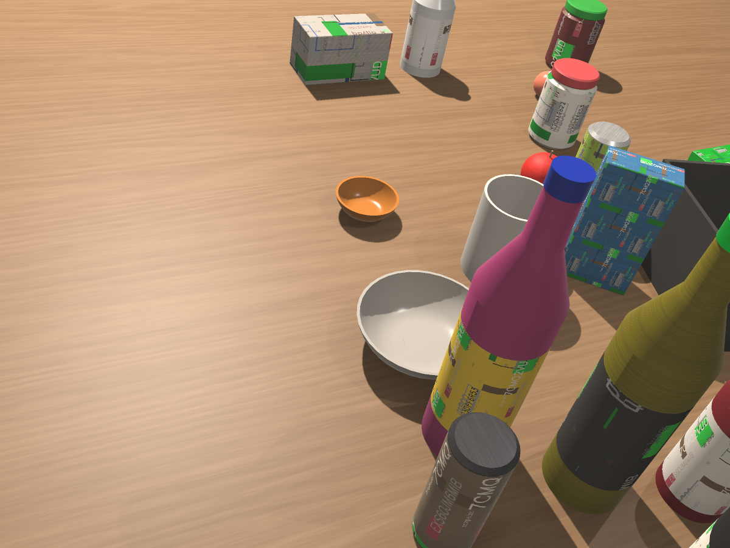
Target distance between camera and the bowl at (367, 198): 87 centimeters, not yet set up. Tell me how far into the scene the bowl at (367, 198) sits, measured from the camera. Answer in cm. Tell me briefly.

Close to 91 centimeters.

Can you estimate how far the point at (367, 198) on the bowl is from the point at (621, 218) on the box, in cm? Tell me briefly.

approx 30 centimeters

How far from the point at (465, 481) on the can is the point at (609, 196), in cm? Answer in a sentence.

They're about 41 centimeters apart.

